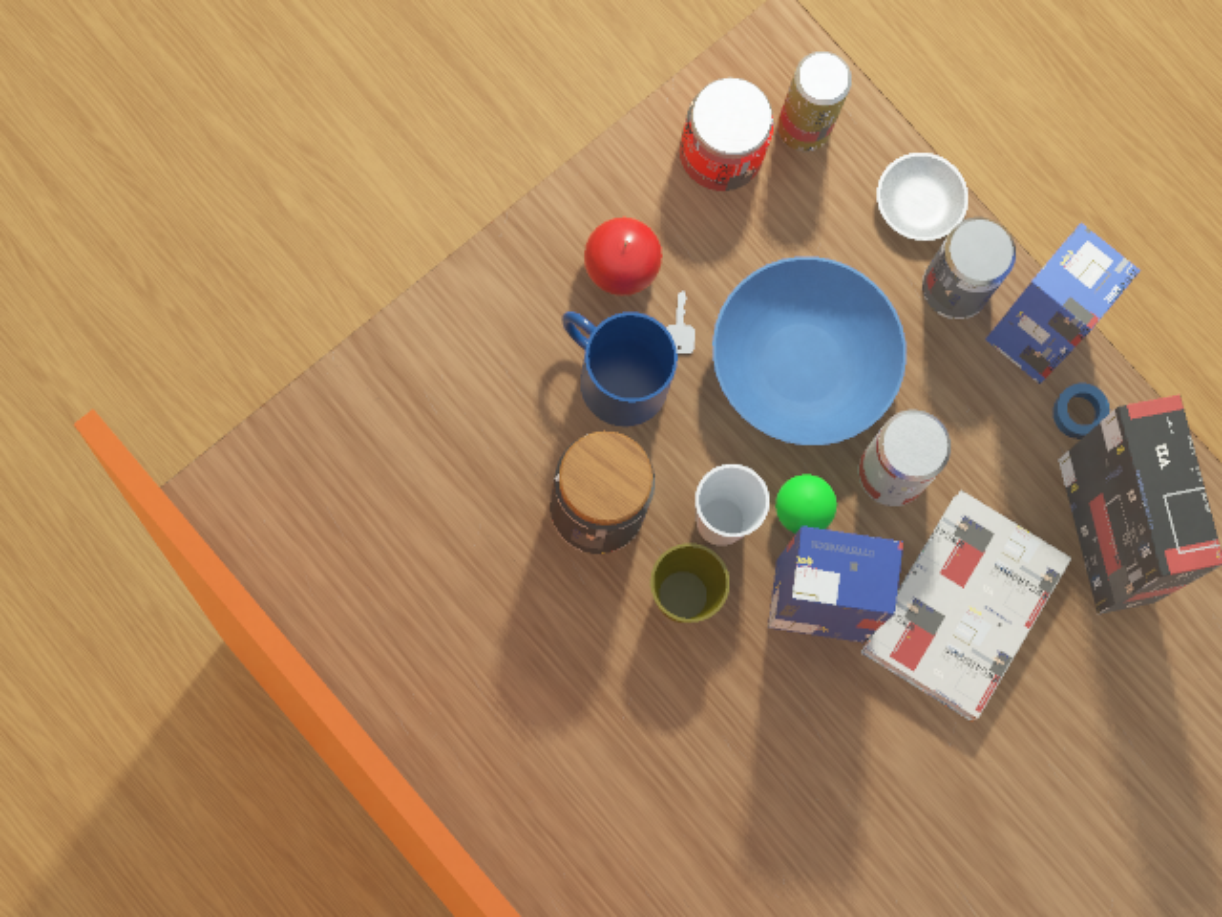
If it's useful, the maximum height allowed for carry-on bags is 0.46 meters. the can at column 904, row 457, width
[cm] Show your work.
Distance from the camera: about 217.2 cm
Edge pixels: (879, 433), (929, 483)
Apparent size = sqrt((929 - 879)^2 + (483 - 433)^2) = 71 px
Focal length: about 2420 px
Actual size = distance from the camera * apparent size / focal length = 217.2 * 71 / 2420 = 6.4 cm
